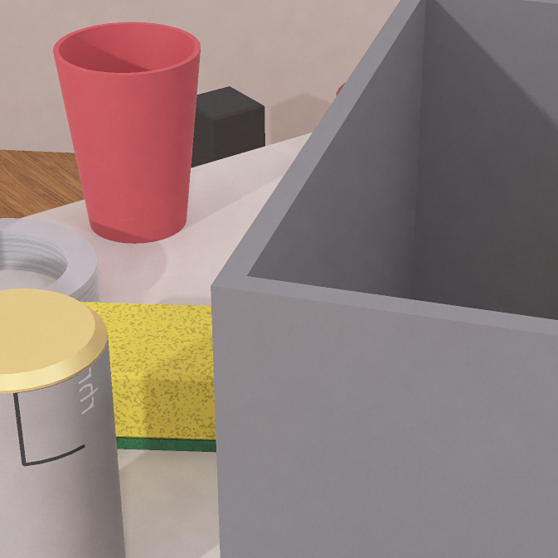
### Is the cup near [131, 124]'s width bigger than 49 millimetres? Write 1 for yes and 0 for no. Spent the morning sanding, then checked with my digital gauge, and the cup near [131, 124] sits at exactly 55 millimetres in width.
1.

